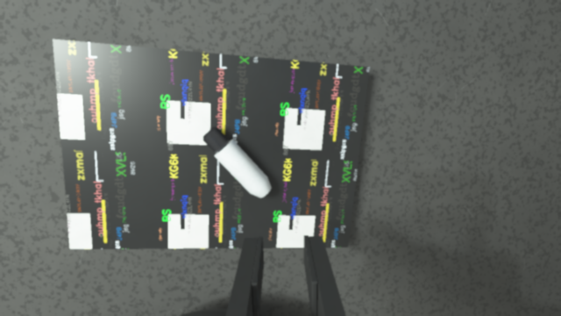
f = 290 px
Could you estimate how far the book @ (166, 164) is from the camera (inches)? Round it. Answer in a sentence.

I'd estimate 7 inches.

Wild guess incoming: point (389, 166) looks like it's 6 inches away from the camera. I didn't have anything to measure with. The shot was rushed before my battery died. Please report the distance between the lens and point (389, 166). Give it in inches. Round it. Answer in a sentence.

It's 9 inches away.

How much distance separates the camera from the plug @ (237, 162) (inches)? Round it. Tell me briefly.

Depth: 7 inches.

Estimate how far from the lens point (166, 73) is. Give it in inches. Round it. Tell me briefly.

Around 7 inches.

